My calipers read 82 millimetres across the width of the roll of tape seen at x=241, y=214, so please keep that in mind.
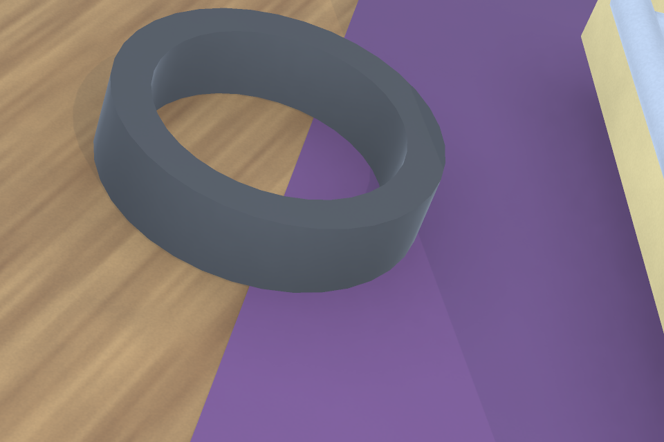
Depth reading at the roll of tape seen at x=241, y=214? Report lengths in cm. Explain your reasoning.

Real span = 8.2 cm, as given
Edge pixels: (102, 107), (433, 195)
Span in pixels = √((433 − 102)² + (195 − 107)²) = 342 px
Focal length ≈ 1650 px
Distance = focal length × real span ÷ span in pixels = 1650 × 8.2 ÷ 342 = 39.6 cm
